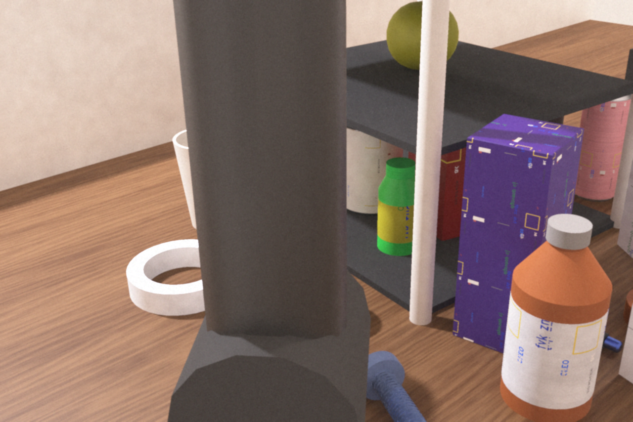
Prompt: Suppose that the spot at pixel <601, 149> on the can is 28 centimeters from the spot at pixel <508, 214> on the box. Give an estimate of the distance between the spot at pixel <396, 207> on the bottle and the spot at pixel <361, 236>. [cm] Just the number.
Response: 6.3

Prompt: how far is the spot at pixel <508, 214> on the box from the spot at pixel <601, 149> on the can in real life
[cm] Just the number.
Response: 28

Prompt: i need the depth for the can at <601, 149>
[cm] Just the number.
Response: 68.7

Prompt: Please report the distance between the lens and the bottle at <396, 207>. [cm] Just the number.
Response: 59.4

